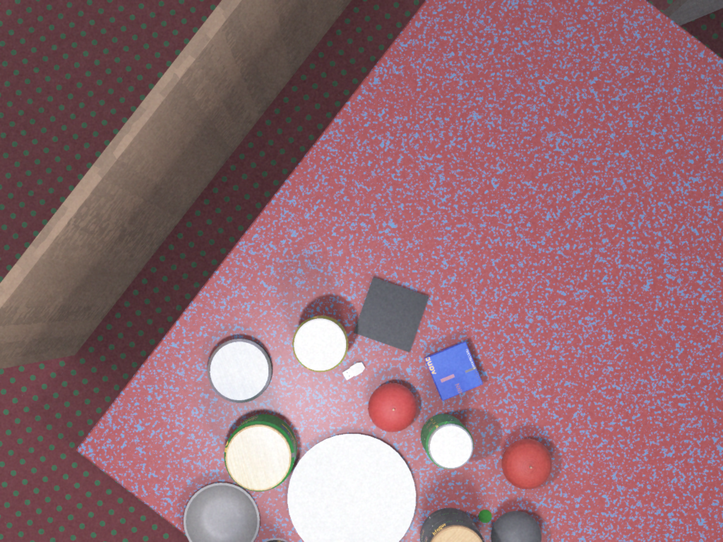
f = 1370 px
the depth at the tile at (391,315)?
Around 183 cm

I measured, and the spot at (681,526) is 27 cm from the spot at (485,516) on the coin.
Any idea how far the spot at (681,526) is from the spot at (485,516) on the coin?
27 cm

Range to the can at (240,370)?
Around 183 cm

